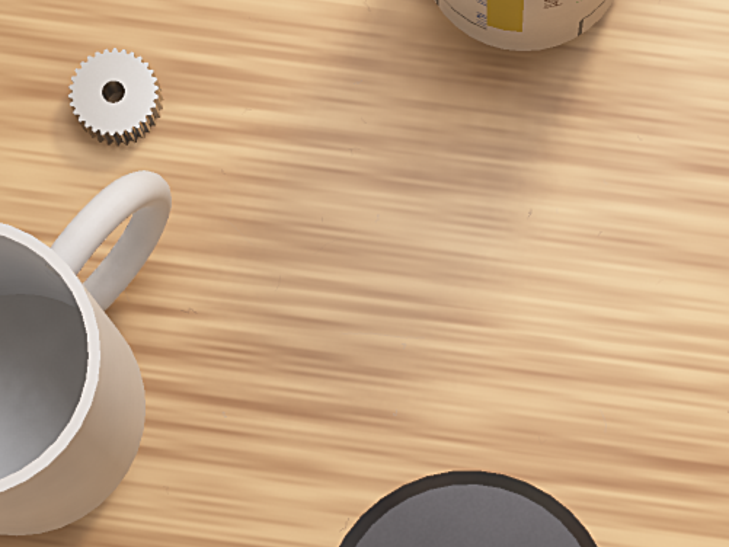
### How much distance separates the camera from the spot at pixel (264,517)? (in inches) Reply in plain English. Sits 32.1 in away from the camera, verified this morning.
That's 32.1 in.

